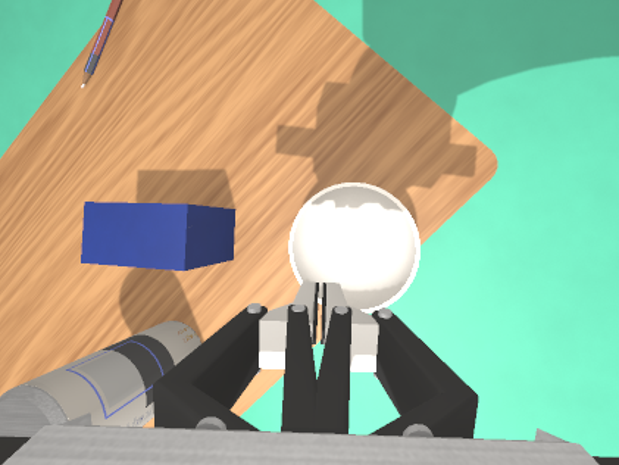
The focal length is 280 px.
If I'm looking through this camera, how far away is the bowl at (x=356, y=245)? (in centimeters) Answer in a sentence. Seen from the camera, the bowl at (x=356, y=245) lies at a depth of 23.9cm.
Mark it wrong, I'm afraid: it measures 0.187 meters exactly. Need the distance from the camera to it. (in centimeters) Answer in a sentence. The z-distance from the camera to the bowl at (x=356, y=245) is 18.7cm.
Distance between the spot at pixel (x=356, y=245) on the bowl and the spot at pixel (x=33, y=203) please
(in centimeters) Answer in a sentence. Taking depth into account, the spot at pixel (x=356, y=245) on the bowl and the spot at pixel (x=33, y=203) are 29cm apart.
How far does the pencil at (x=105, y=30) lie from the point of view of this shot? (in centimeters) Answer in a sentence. Seen from the camera, the pencil at (x=105, y=30) lies at a depth of 23.6cm.
